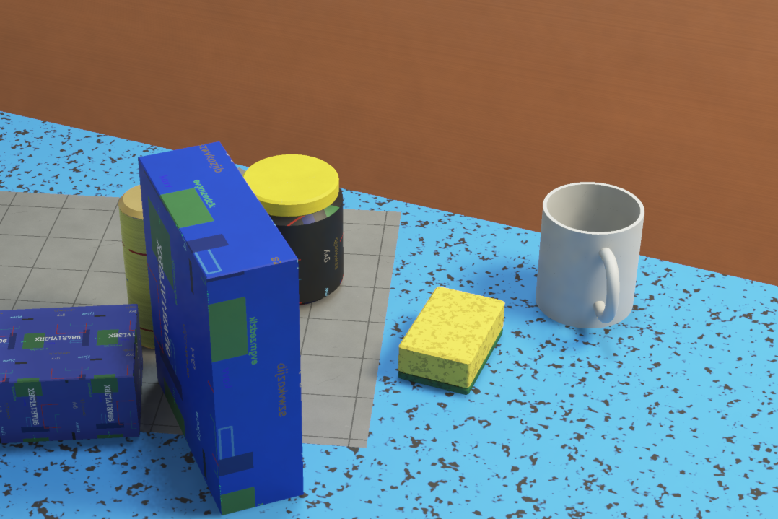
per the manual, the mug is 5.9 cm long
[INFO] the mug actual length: 5.9 cm.
